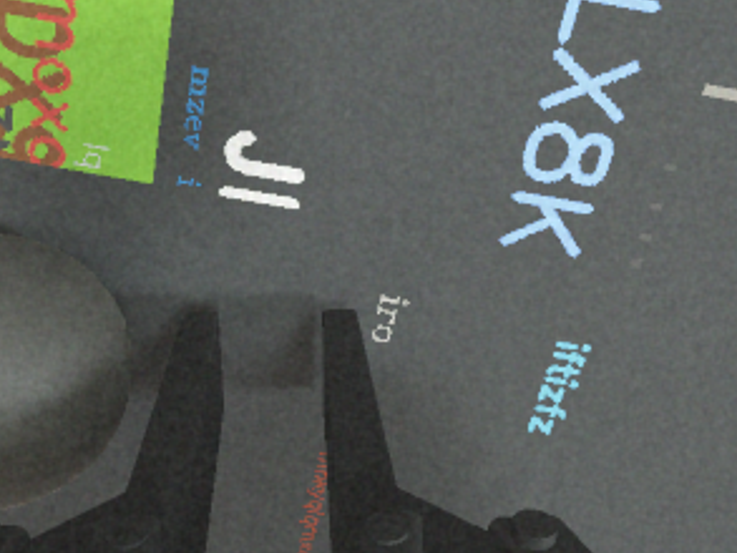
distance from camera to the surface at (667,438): 17cm.
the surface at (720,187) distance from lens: 15cm.
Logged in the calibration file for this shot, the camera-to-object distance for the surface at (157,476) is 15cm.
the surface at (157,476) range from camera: 15cm.
